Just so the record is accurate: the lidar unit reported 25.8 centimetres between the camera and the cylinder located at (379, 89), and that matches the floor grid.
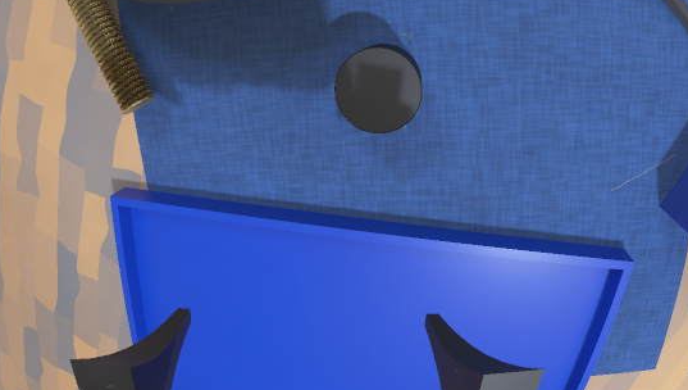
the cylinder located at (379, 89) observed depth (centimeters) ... 25.8
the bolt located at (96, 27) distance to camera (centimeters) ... 28.4
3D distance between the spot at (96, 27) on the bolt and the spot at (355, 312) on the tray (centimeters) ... 28.1
